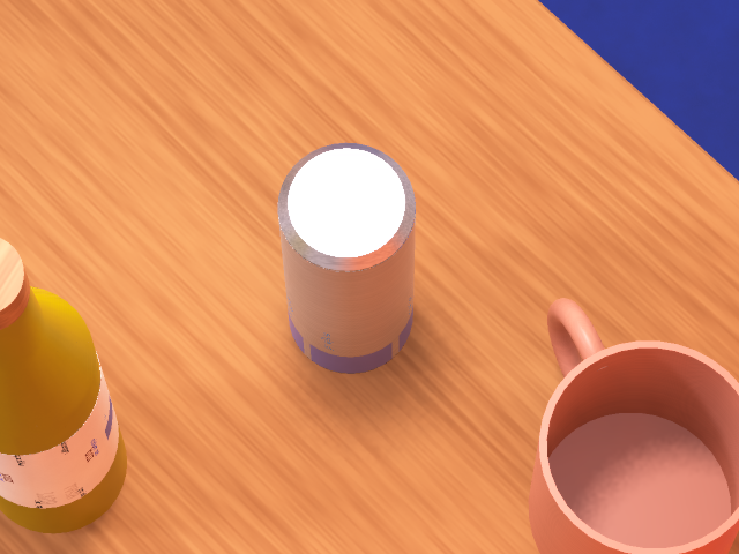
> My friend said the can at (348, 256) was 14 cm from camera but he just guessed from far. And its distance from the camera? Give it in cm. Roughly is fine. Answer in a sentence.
The distance between the lens and the can at (348, 256) is 106 cm.
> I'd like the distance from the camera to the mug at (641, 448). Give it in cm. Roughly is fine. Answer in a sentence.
The range from the camera to the mug at (641, 448) is 117 cm.
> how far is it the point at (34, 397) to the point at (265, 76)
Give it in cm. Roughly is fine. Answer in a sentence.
From the point at (34, 397) to the point at (265, 76) it is 26 cm.
